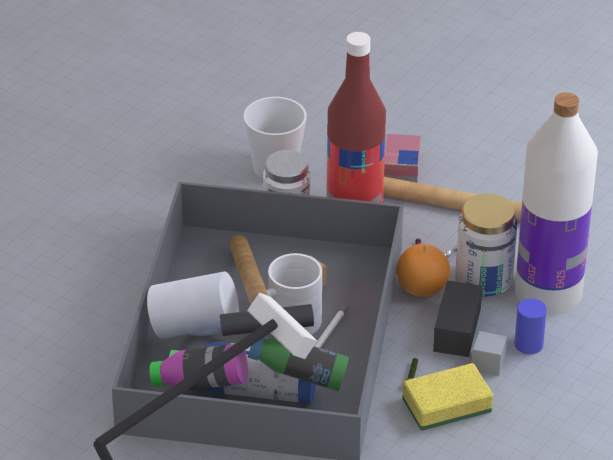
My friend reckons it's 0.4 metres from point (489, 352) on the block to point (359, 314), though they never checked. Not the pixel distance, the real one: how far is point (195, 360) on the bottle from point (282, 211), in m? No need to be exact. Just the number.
0.4
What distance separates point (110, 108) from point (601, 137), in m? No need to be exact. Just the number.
0.7
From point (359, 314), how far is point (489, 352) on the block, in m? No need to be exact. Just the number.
0.2
